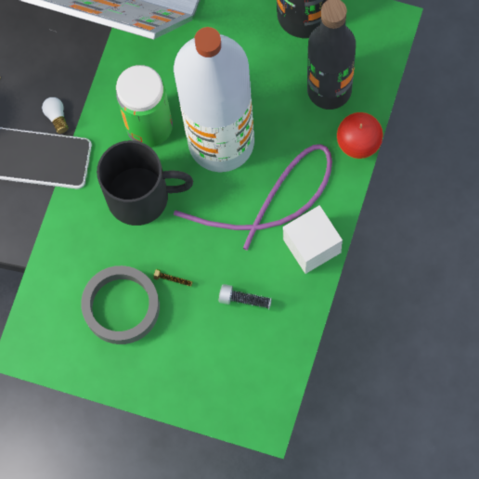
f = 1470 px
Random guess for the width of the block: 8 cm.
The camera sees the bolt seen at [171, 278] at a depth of 191 cm.
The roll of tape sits 190 cm from the camera.
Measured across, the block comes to 6 cm.
